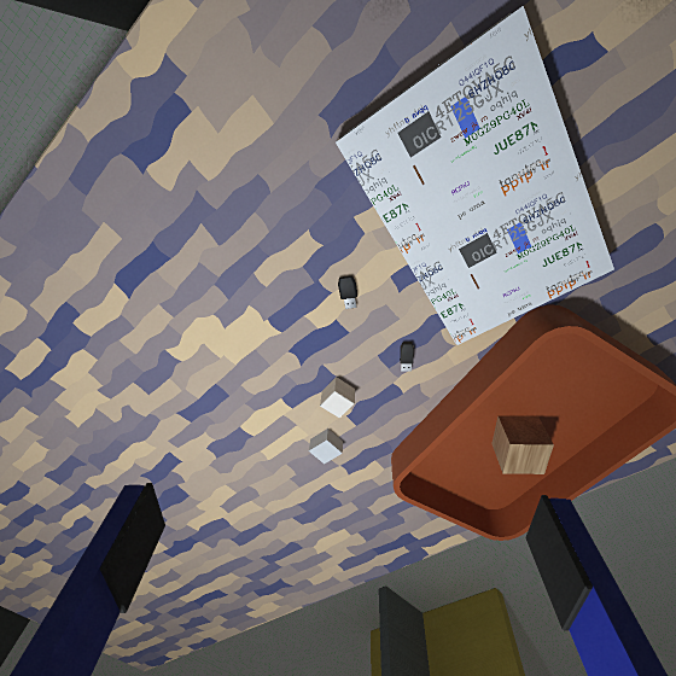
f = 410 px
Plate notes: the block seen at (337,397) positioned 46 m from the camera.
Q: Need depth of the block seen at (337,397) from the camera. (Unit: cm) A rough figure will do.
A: 46 m can't be right. It looks like about 46 cm.
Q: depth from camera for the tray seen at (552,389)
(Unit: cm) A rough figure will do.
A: 47 cm
